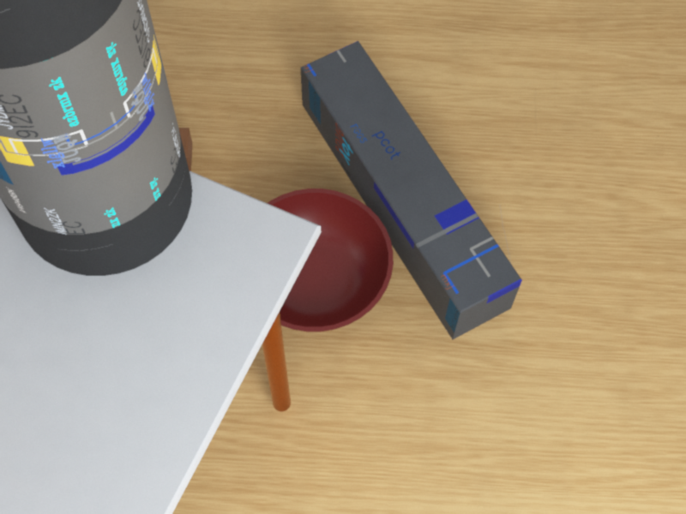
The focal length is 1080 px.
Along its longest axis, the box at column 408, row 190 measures 7.8 inches.
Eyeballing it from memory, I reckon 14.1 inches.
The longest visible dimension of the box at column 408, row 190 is 7.8 inches.
